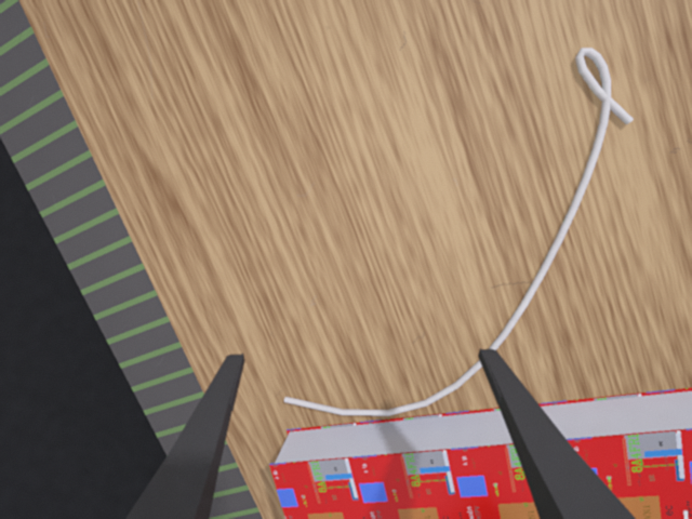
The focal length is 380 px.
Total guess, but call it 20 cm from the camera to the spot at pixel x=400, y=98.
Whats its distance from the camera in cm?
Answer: 19.4 centimeters.
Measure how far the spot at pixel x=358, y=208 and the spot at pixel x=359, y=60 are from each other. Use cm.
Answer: 7.6 centimeters.
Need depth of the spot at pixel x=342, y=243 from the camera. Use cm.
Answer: 21.6 centimeters.
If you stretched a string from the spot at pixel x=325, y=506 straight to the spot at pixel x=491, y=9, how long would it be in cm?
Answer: 27.6 centimeters.
